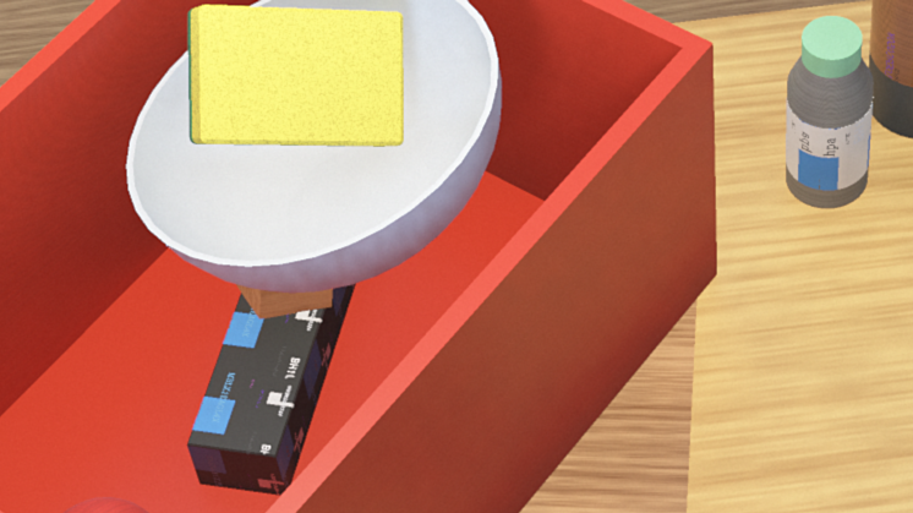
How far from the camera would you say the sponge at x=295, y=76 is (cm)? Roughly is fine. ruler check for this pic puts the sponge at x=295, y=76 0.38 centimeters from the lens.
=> That 0.38 centimeters doesn't fit this picture. I'd estimate 114 centimeters.
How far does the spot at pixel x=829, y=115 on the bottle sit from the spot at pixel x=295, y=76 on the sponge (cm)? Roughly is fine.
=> It comes to 27 centimeters.
